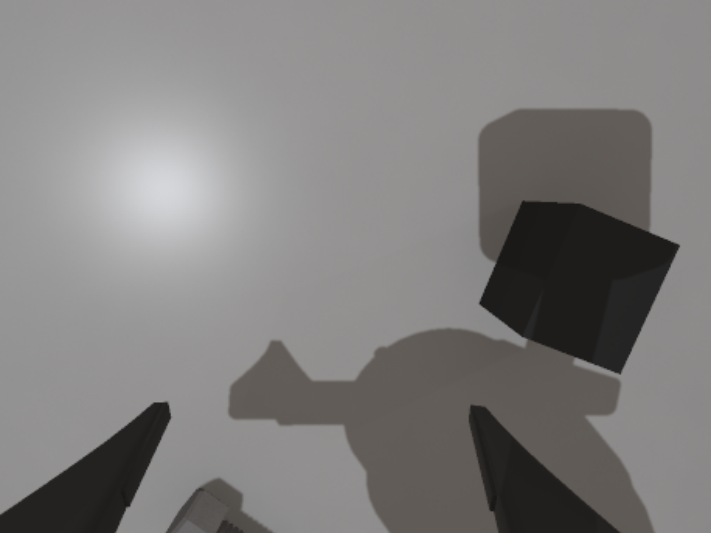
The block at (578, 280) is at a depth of 14 centimeters.
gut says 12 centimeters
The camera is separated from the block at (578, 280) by 14 centimeters.
